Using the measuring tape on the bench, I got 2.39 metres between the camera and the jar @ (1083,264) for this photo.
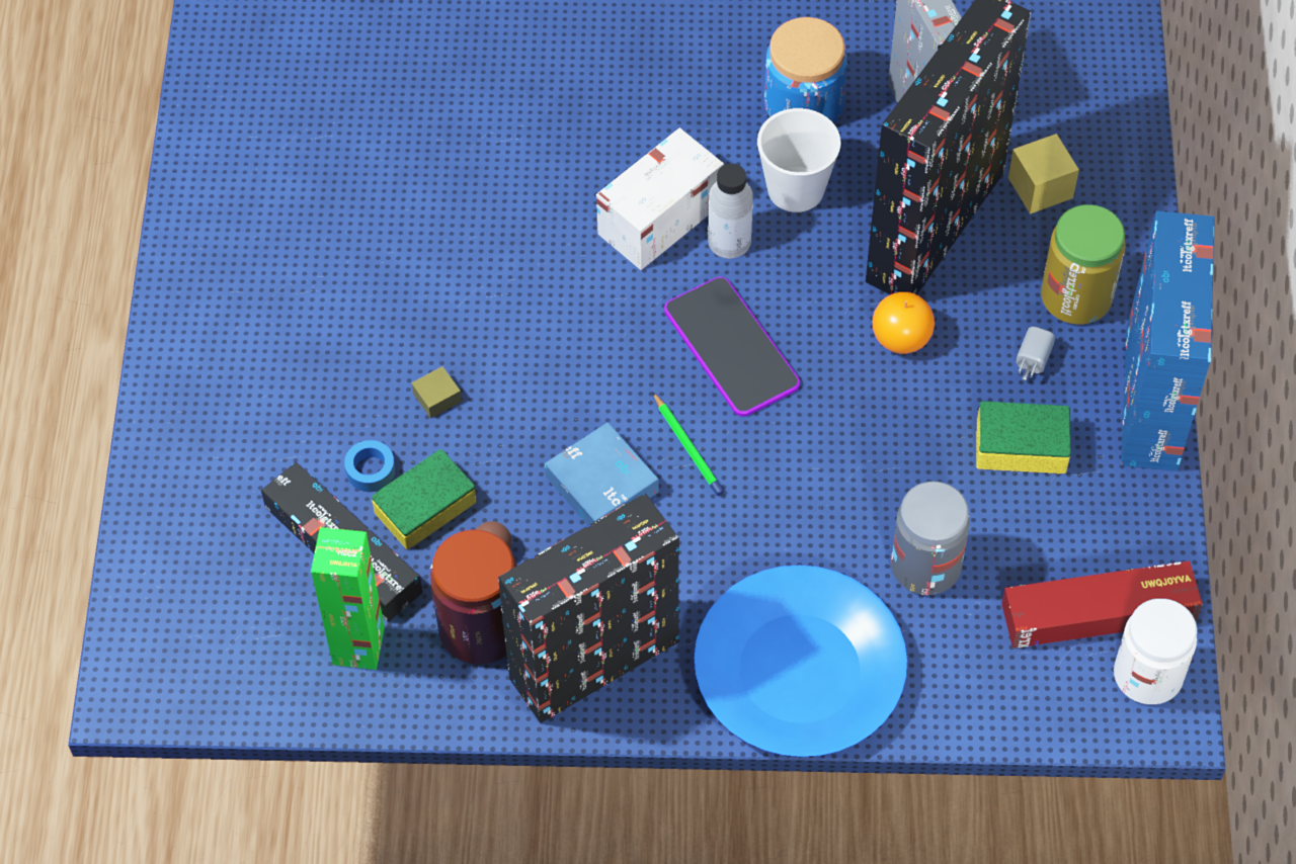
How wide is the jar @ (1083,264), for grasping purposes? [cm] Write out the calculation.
Depth ≈ 239.0 cm, as given
Edges: (1048, 256), (1118, 272)
Apparent size = √((1118 − 1048)² + (272 − 256)²) = 72 px
Focal length ≈ 2850 px
Physical size = depth × apparent size / focal length = 239.0 × 72 / 2850 = 6.0 cm
